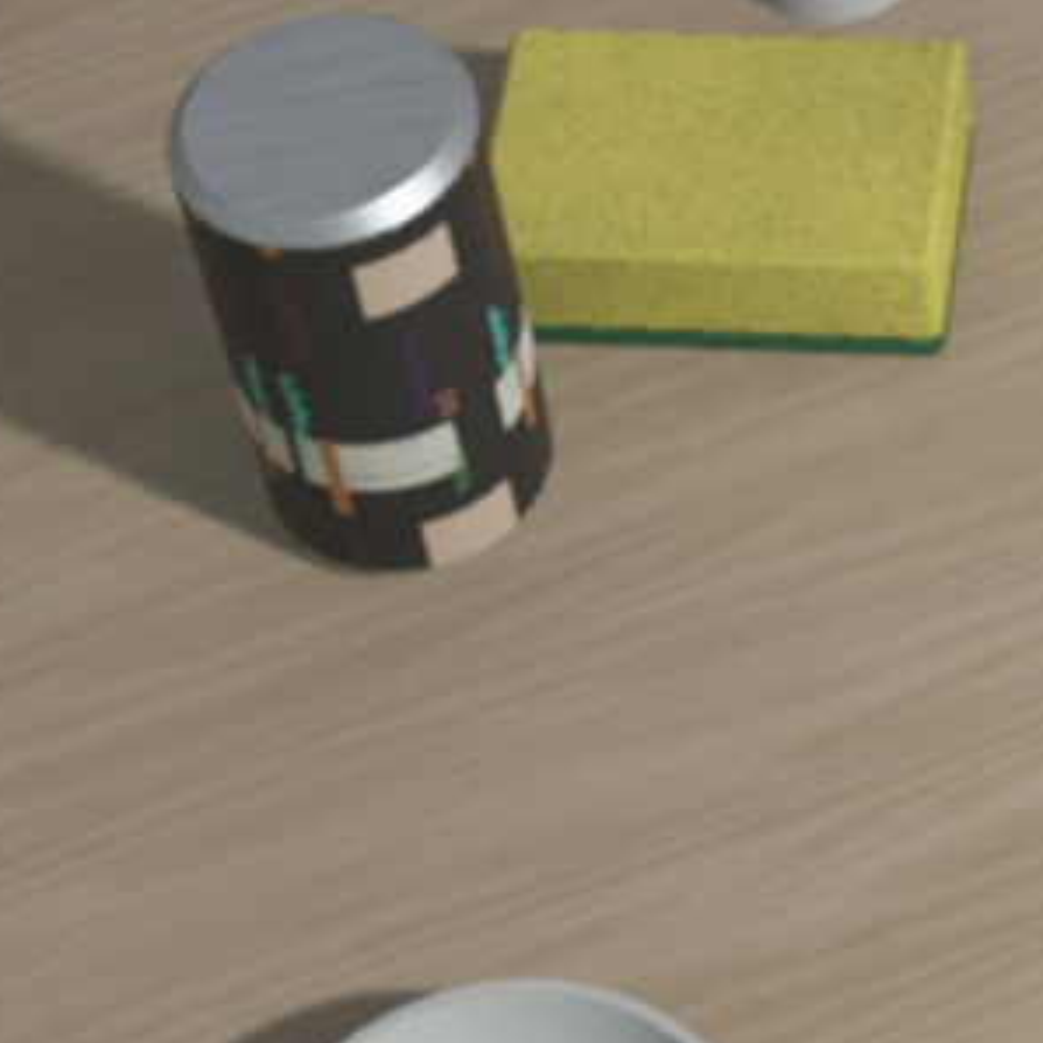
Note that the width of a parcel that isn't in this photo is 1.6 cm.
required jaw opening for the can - 6.4 cm
